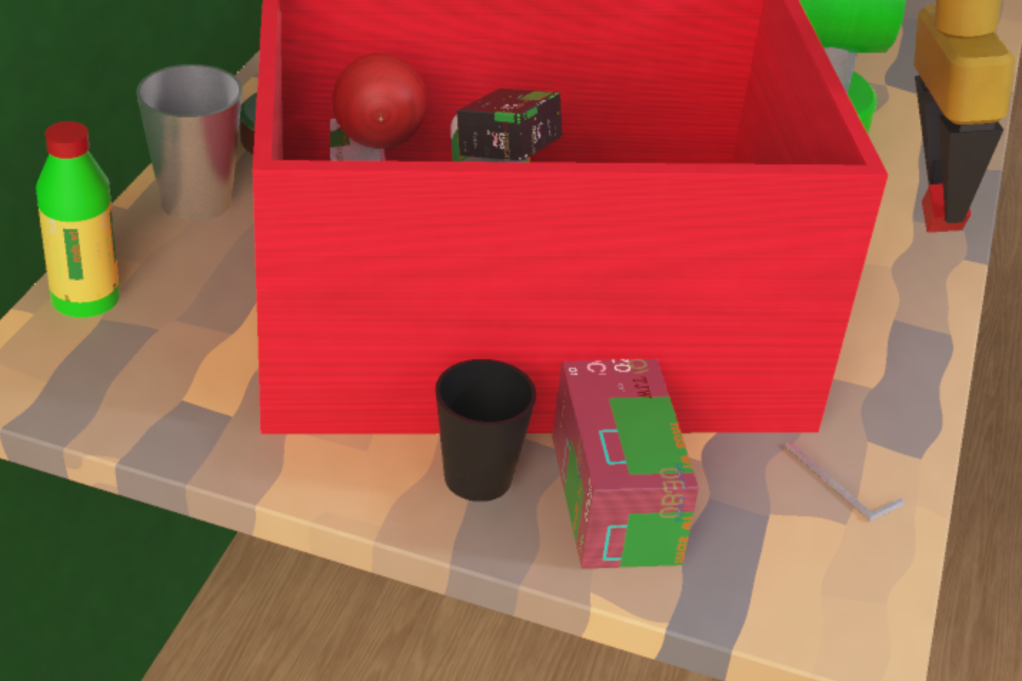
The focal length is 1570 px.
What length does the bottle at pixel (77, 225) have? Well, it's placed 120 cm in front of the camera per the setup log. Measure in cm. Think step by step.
Distance = 120.0 cm, as given
Endpoints: (64, 121), (88, 316)
Apparent size = √((88 − 64)² + (316 − 121)²) = 196 px
Physical size = distance × apparent size ÷ focal length = 120.0 × 196 ÷ 1570 = 15.0 cm
